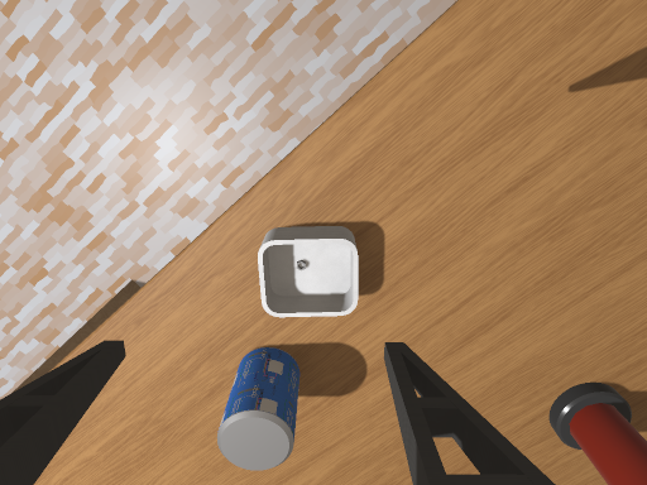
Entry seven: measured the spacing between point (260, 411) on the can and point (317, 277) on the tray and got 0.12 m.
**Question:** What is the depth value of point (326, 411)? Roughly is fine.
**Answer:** Depth: 0.42 m.

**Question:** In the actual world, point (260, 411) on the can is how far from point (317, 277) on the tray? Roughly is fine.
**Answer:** From what you told me, 0.12 m.

